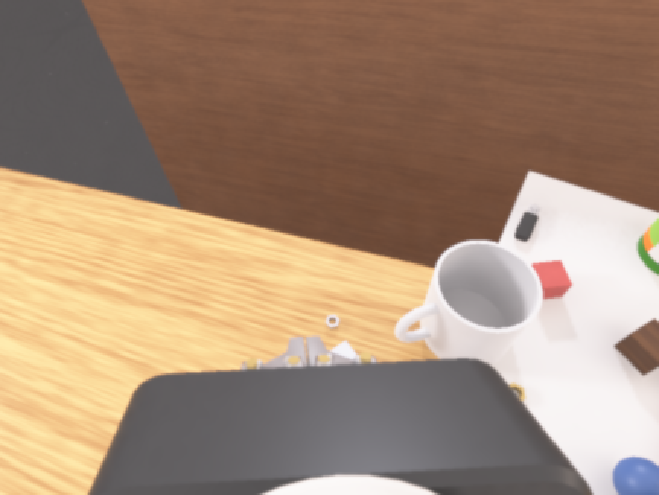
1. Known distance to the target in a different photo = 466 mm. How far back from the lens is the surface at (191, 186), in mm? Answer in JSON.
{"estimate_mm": 1203}
